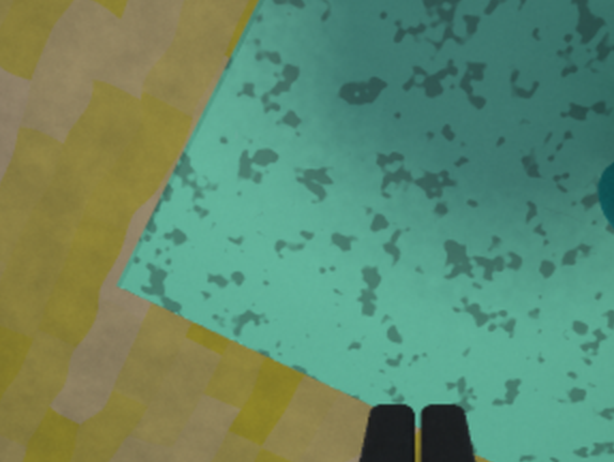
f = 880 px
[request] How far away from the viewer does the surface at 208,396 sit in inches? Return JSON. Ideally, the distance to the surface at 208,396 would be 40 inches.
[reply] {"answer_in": 49.8}
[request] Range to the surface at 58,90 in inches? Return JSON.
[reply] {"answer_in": 42.5}
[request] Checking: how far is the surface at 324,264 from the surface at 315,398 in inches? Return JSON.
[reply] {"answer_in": 35.7}
